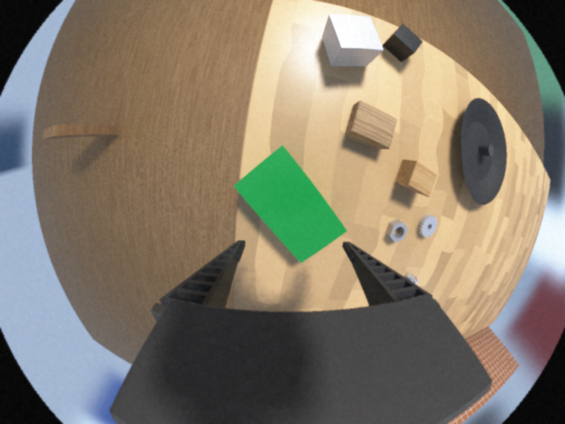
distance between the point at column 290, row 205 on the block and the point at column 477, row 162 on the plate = 33 centimeters
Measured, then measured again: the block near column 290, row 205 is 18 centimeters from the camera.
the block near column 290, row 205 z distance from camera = 18 centimeters
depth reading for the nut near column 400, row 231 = 22 centimeters
